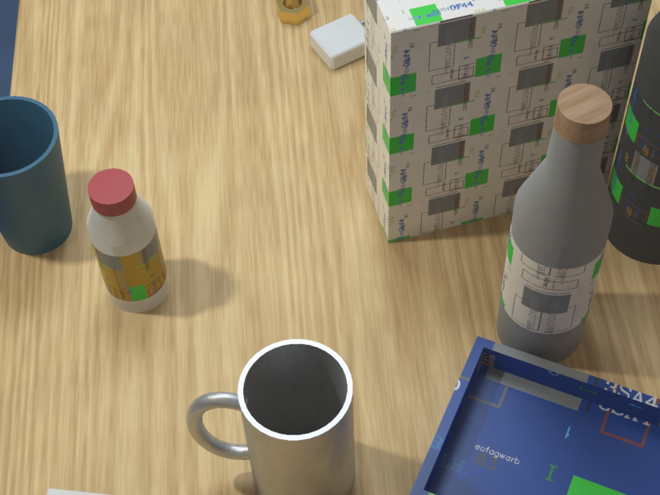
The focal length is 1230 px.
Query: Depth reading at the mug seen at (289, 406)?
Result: 78.6 centimetres.
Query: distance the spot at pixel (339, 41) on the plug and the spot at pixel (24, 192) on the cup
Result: They're about 30.4 centimetres apart.
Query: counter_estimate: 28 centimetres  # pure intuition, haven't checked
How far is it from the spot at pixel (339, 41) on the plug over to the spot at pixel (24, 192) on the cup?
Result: I'd say 30.4 centimetres.
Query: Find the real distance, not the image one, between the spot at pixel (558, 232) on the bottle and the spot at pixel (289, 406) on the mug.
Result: Roughly 20.4 centimetres in a straight line.
